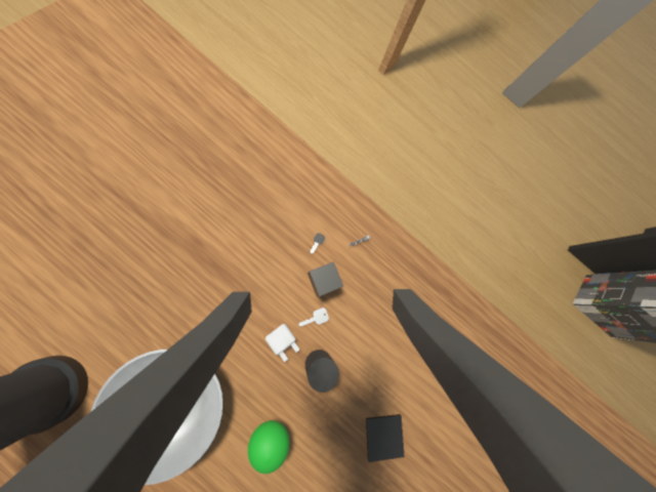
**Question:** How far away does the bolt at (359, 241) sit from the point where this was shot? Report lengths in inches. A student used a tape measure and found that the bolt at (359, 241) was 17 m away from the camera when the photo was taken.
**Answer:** I think there's been a mix-up: it looks like 17.1 inches, not 17 m.

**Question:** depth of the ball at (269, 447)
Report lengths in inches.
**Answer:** approx. 12.1 inches

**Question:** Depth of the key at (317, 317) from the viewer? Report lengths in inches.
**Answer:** approx. 15.7 inches

